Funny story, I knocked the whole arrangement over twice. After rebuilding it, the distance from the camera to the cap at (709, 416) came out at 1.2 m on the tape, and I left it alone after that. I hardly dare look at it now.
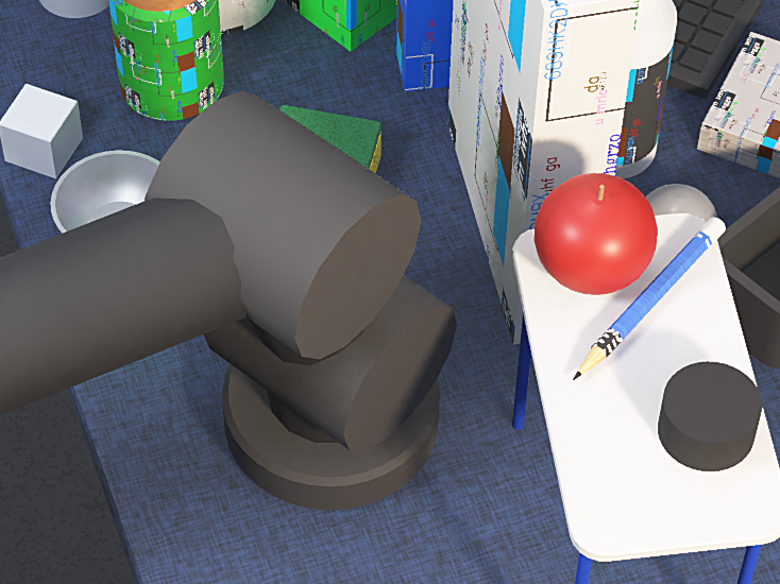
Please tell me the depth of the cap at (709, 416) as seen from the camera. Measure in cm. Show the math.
Distance = 120.0 cm (from the question)
There's nothing to calculate: the depth is 120.0 cm.
